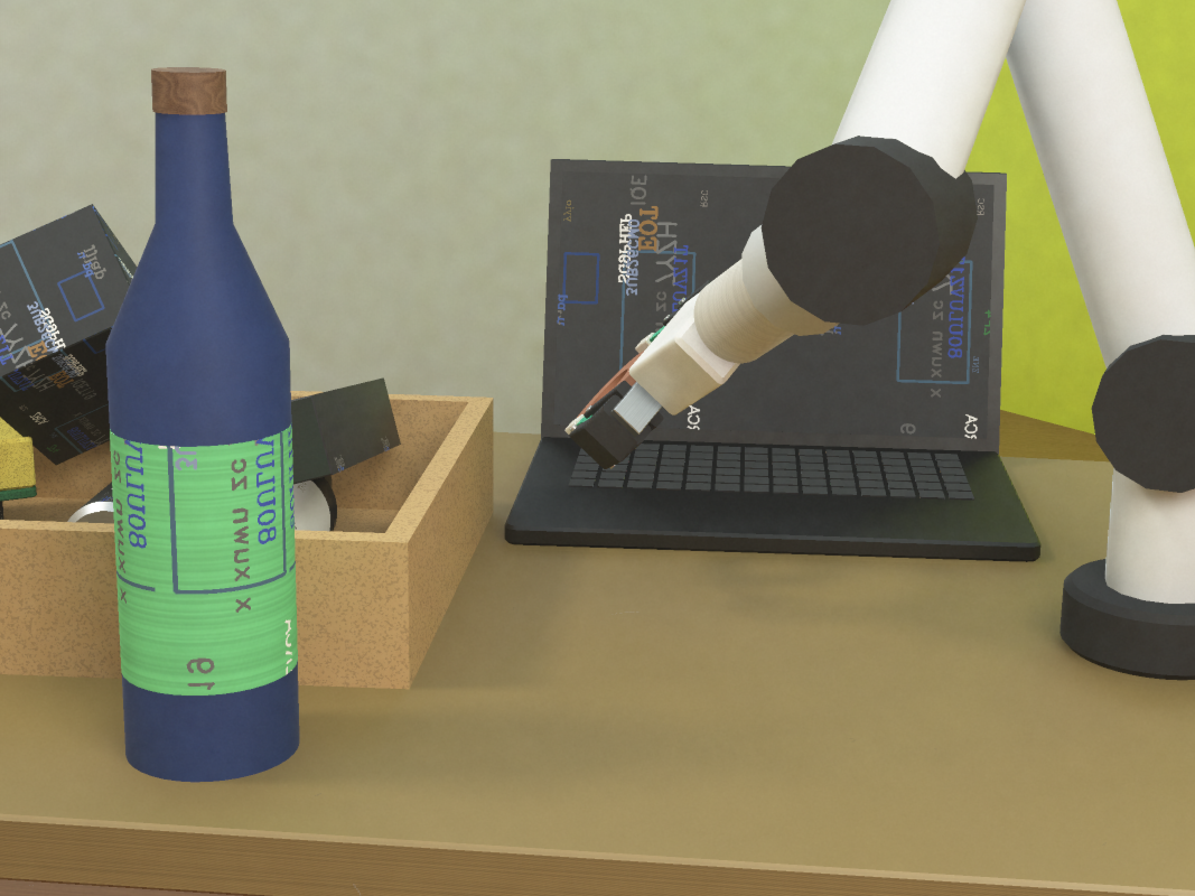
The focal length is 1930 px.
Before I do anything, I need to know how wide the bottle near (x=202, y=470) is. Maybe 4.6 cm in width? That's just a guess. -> The physical width of the bottle near (x=202, y=470) comes out to 7.4 cm.
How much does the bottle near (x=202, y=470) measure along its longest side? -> The overall length of the bottle near (x=202, y=470) works out to 30.3 cm.
